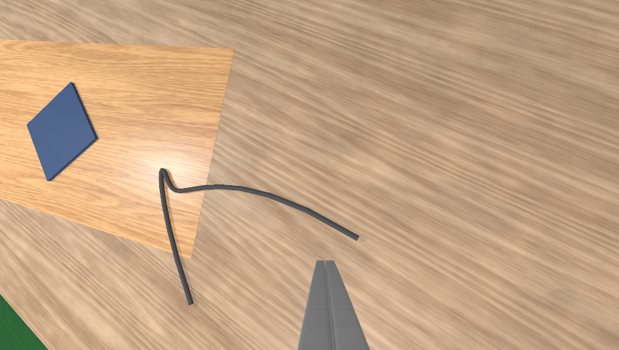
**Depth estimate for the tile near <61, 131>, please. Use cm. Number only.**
40.9

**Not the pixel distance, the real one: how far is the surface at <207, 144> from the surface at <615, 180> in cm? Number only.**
40

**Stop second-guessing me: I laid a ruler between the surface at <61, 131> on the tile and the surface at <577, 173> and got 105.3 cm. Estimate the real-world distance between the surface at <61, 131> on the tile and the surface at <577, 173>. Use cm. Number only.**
105.3

